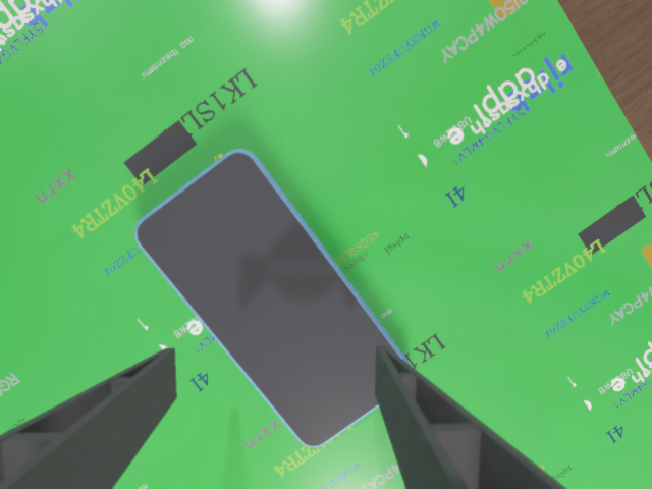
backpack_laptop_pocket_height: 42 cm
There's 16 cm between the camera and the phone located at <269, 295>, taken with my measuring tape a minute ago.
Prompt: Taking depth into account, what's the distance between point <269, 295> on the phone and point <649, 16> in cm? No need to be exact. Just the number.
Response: 127

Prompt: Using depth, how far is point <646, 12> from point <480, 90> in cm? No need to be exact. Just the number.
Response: 113

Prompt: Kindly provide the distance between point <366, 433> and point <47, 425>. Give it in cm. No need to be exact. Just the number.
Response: 16

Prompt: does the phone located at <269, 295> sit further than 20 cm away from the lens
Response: nope

